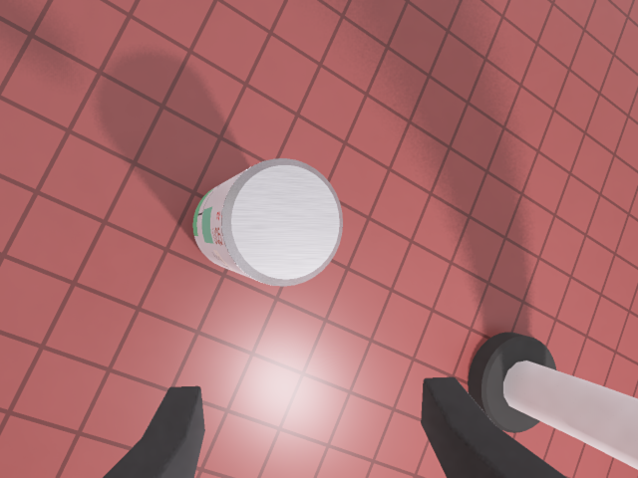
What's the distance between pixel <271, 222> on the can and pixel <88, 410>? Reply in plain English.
Pixel <271, 222> on the can and pixel <88, 410> are 8 inches apart.
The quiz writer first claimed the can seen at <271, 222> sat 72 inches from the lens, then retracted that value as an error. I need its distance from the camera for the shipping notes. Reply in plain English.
The can seen at <271, 222> sits 8.6 inches from the camera.
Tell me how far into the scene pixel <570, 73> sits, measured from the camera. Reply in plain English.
Pixel <570, 73> has a depth from the camera of 18.5 inches.
